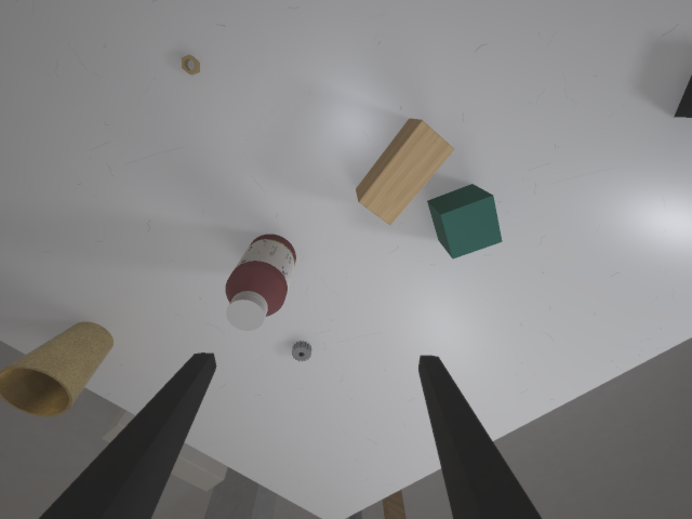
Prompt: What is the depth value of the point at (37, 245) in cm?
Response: 33.9 cm, roughly.

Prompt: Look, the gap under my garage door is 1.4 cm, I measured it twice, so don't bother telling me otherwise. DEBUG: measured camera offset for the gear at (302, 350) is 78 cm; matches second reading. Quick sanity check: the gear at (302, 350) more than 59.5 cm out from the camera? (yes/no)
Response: Yes.

